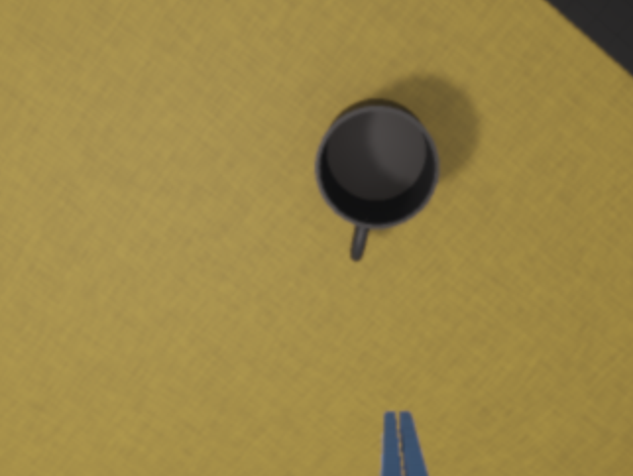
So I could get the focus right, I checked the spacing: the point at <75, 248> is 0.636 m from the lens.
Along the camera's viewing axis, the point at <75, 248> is 0.636 m out.
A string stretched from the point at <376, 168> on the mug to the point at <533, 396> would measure 0.312 m.
